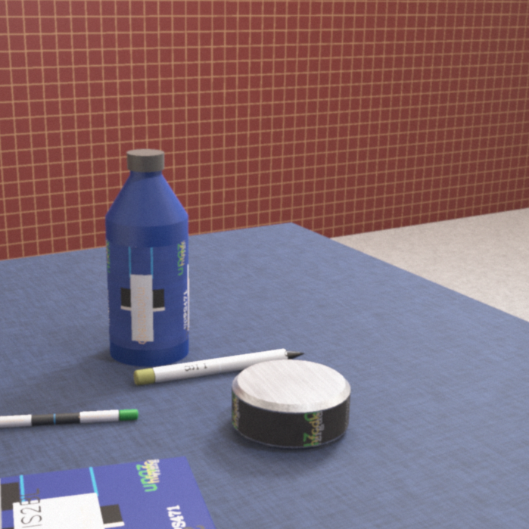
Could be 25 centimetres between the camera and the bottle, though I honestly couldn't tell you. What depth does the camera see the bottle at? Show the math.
True span ~ 6.6 cm
Edges: (107, 258), (188, 257)
Span in the image = sqrt((188 - 107)**2 + (258 - 257)**2) = 81 px
Focal length ~ 920 px
Distance = focal length * true span / span in the image = 920 * 6.6 / 81 = 75.0 cm
